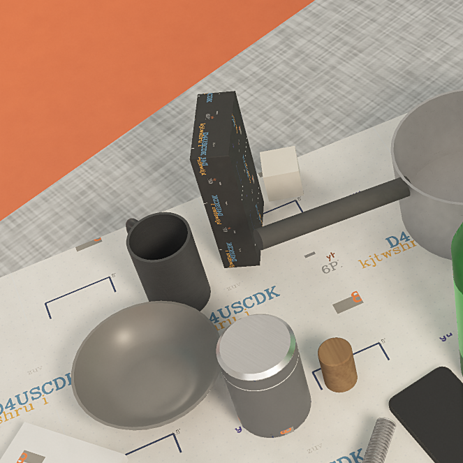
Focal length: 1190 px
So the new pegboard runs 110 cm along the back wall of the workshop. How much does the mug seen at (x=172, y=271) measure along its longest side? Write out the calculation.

Depth ≈ 122.4 cm
Edges: (150, 214), (180, 302)
Size in the image = √((180 − 150)² + (302 − 214)²) = 93 px
True size = depth × size in the image ÷ focal length = 122.4 × 93 ÷ 1190 = 9.6 cm
